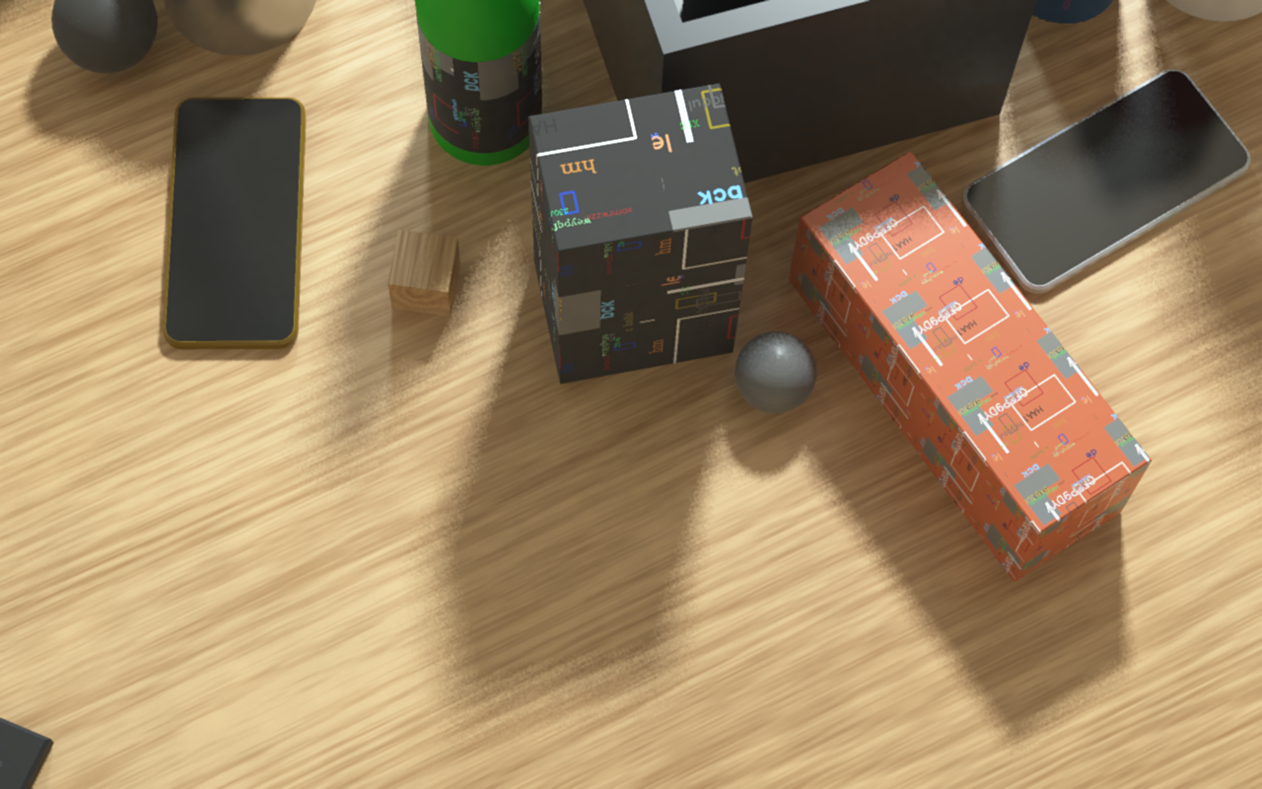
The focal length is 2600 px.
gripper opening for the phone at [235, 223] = 0.07 metres
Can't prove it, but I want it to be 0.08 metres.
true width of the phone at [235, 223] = 0.07 metres
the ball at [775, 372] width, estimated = 0.04 metres
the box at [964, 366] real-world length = 0.21 metres
